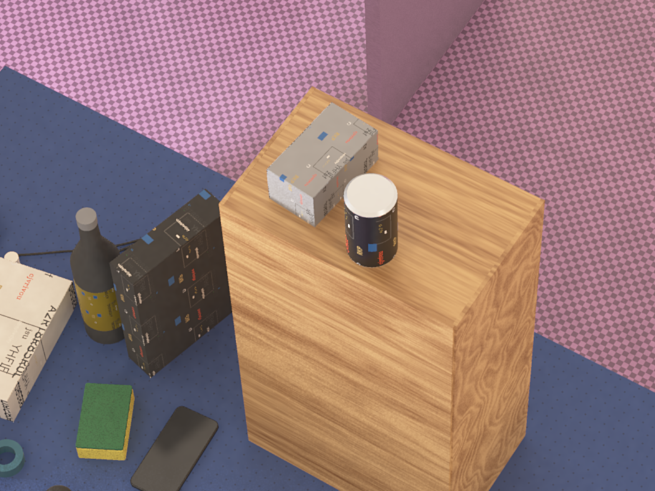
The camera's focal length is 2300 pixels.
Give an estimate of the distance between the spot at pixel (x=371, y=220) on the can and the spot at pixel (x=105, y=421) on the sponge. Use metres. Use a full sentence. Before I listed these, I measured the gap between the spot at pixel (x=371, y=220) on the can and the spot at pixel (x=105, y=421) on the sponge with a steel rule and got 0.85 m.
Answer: Measured point to point, the spot at pixel (x=371, y=220) on the can and the spot at pixel (x=105, y=421) on the sponge are 0.85 m apart.
